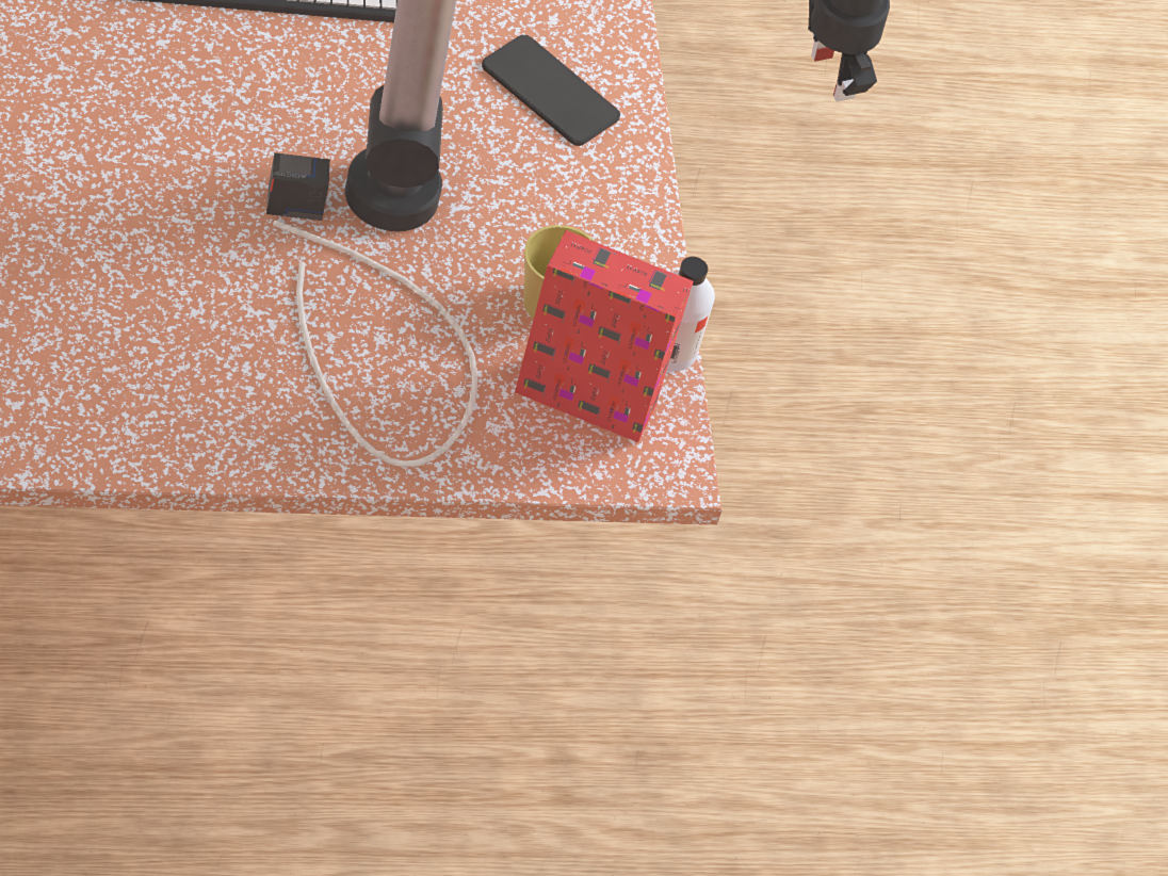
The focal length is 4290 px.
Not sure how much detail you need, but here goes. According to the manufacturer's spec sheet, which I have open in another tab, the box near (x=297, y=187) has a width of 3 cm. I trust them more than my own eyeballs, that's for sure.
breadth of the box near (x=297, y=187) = 3 cm
